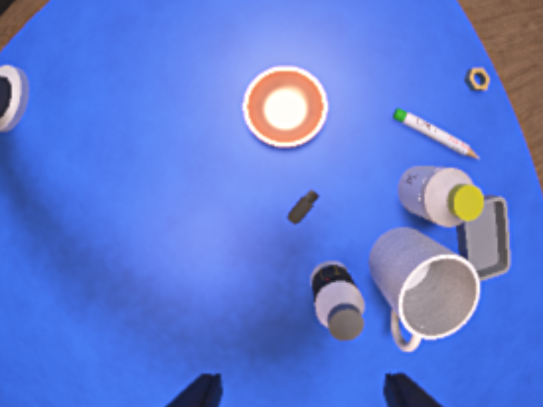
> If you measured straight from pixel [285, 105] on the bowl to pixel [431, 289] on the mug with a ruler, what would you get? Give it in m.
0.25
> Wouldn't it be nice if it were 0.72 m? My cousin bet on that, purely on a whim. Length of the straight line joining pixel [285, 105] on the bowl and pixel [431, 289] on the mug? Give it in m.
0.25
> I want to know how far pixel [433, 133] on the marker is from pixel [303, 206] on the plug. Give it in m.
0.16
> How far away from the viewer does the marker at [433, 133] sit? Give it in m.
0.33
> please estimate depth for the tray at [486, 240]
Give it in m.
0.35
